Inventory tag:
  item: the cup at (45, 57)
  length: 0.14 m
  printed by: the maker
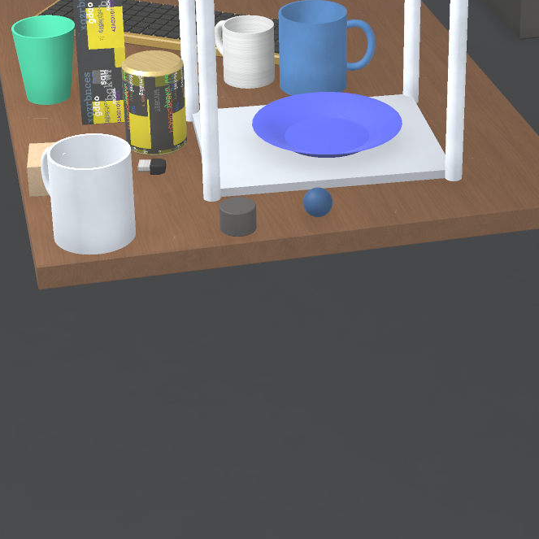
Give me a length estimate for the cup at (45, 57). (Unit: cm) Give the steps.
True size = 14.0 cm, as given
No estimate is needed, so the answer is 14.0 cm.
